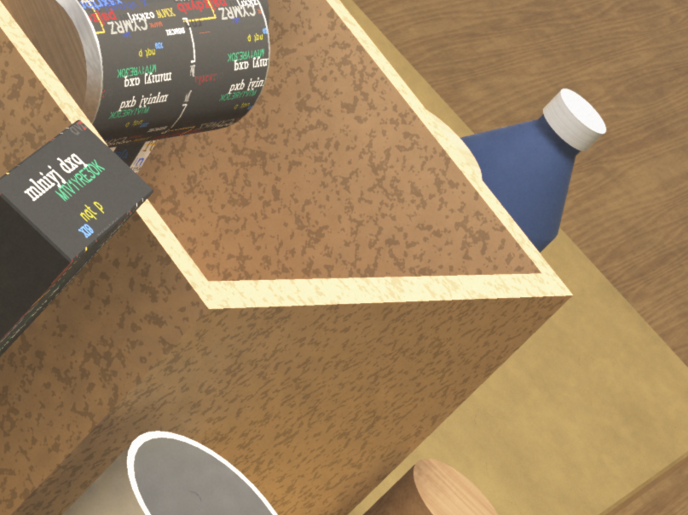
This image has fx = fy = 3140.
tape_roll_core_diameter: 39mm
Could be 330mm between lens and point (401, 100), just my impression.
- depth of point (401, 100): 1436mm.
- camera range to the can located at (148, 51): 1258mm.
